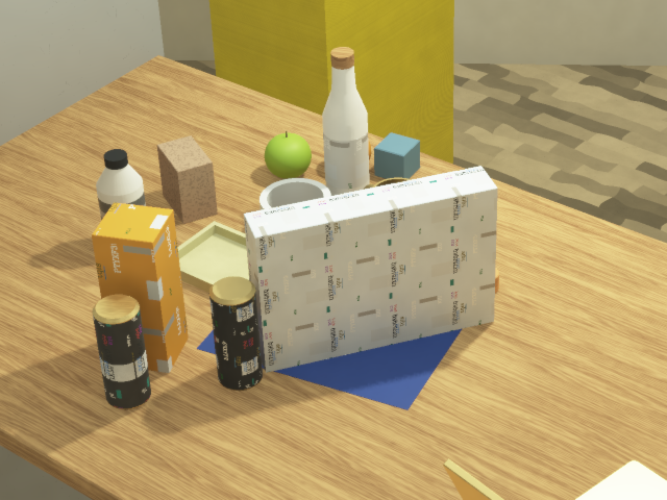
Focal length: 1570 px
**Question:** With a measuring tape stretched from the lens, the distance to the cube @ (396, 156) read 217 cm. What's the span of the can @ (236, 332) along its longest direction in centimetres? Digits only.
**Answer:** 14

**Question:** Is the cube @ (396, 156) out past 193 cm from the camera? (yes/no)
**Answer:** Yes.

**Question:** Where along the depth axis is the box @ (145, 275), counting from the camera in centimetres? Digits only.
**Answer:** 179

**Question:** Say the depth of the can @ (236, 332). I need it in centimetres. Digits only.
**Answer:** 179

